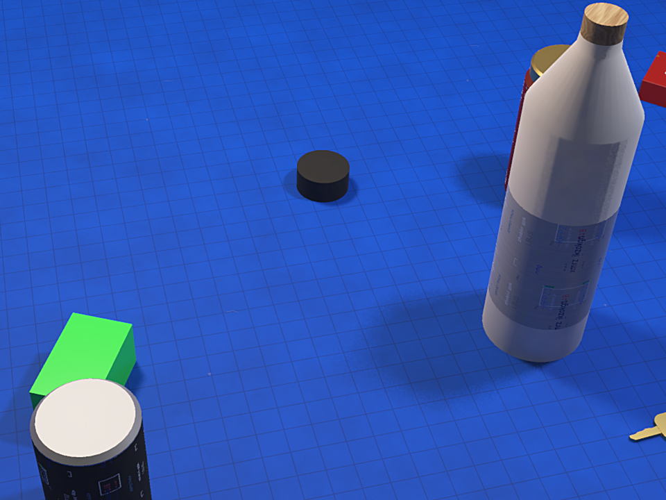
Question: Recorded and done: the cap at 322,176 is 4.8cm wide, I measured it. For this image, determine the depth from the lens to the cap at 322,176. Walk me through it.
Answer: Actual span ≈ 4.8 cm (from the question)
Edges: (297, 176), (348, 176)
Apparent span = 348 - 297 = 51 px
Focal length ≈ 1120 px
Distance = focal length * actual span / apparent span = 1120 * 4.8 / 51 = 105.4 cm
